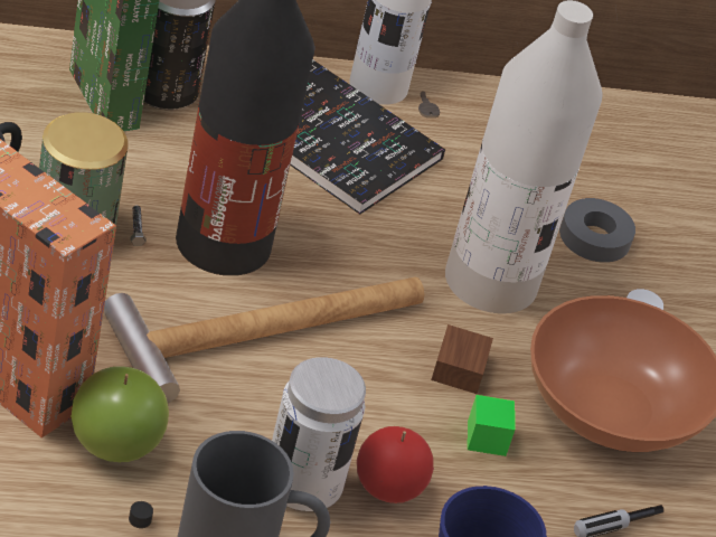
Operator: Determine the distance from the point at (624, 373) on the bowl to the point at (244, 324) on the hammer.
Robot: The 3D distance between the point at (624, 373) on the bowl and the point at (244, 324) on the hammer comes to 0.35 m.
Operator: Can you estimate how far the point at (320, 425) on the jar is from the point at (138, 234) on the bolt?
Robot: The 3D distance between the point at (138, 234) on the bolt and the point at (320, 425) on the jar comes to 0.34 m.
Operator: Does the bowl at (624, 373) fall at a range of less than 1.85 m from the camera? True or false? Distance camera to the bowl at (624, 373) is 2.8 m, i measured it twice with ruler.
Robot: False
